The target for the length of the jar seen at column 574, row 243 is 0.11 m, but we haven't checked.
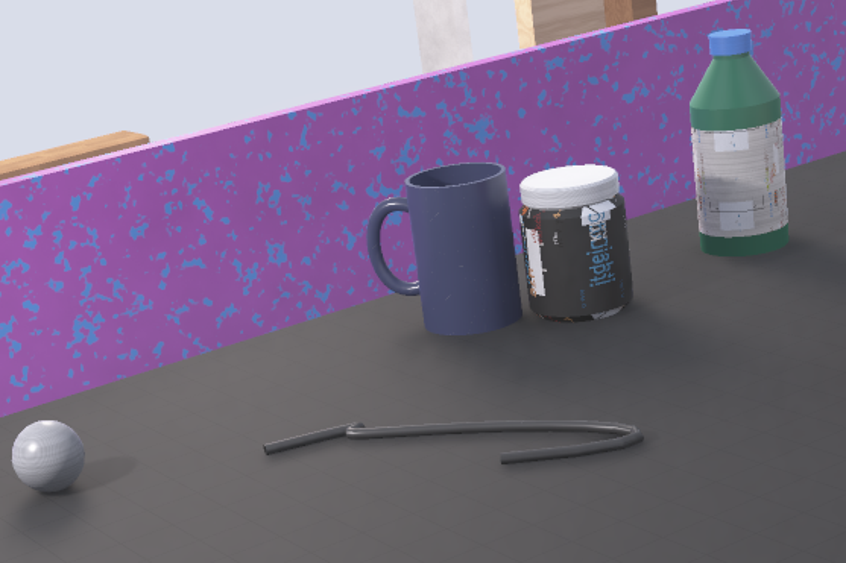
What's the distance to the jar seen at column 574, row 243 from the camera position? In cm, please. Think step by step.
Real size ≈ 10.5 cm
Endpoints: (567, 168), (584, 320)
Size in the image = sqrt((584 - 567)^2 + (320 - 168)^2) = 153 px
Focal length ≈ 1870 px
Distance = focal length * real size / size in the image = 1870 * 10.5 / 153 = 128.3 cm
